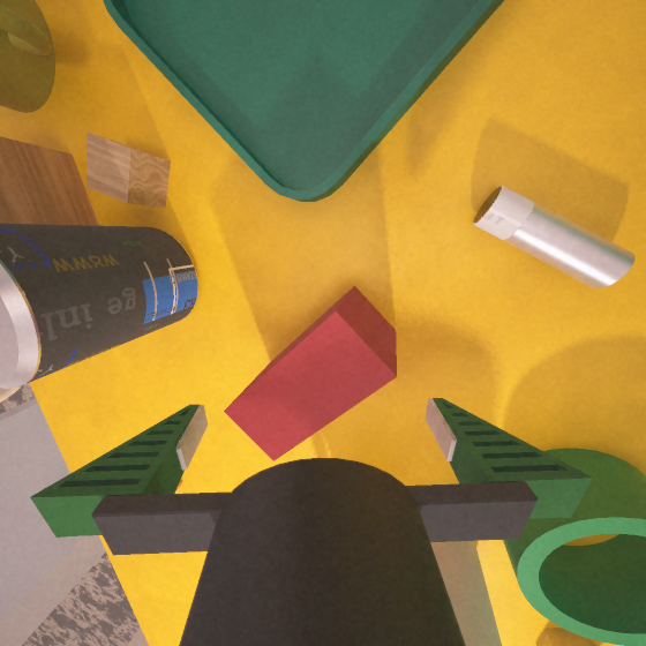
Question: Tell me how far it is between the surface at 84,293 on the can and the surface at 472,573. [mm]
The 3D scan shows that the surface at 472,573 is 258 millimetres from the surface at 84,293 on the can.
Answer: The stated value is 258 millimeters.

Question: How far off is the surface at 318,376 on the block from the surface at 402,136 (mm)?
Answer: 123 millimeters

